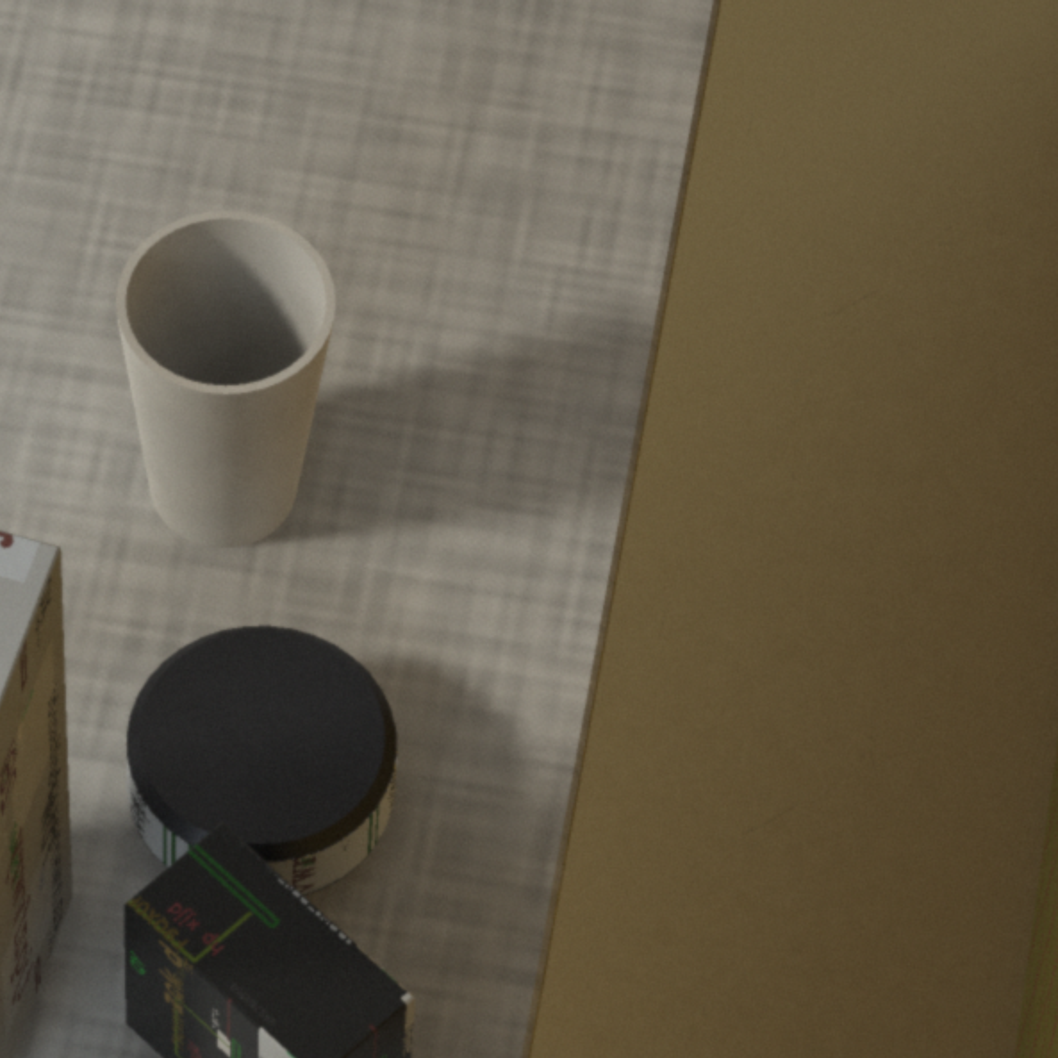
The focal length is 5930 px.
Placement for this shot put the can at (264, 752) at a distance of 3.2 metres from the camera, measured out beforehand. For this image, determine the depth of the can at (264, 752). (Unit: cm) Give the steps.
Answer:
Distance = 320.0 cm, as given
So the depth is 320.0 cm.
